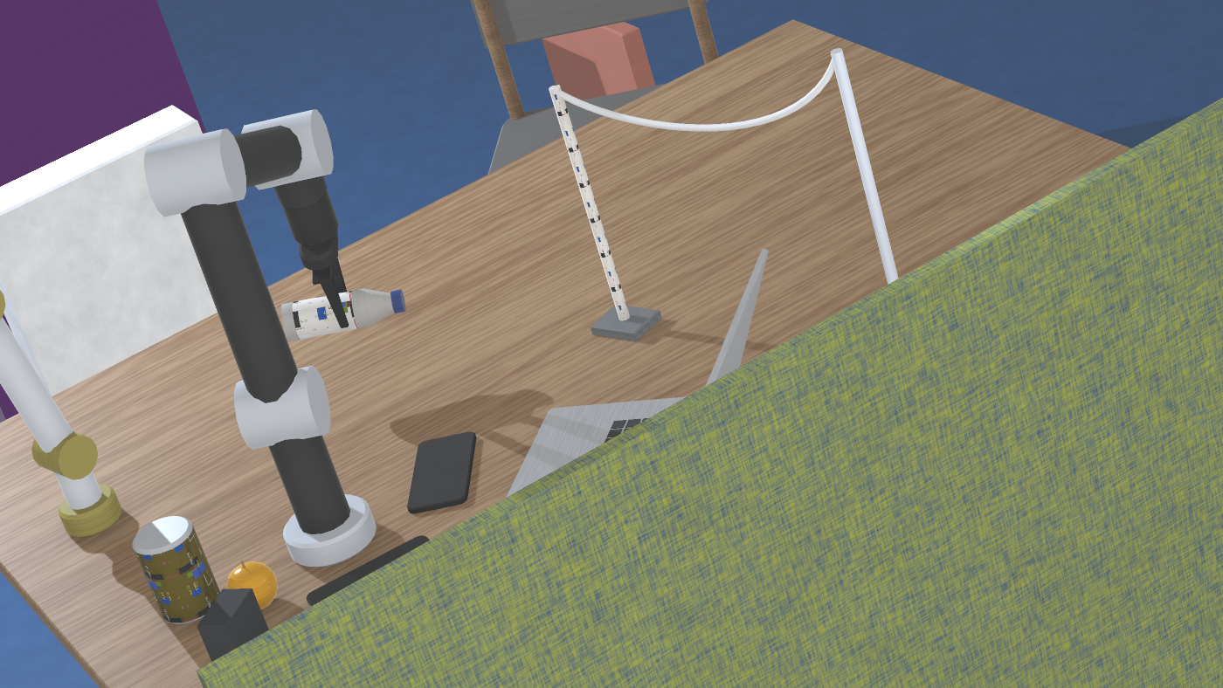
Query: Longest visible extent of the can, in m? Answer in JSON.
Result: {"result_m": 0.13}
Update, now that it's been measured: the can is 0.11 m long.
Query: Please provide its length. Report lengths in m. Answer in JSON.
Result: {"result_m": 0.11}
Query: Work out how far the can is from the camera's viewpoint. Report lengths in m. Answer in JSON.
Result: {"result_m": 2.79}
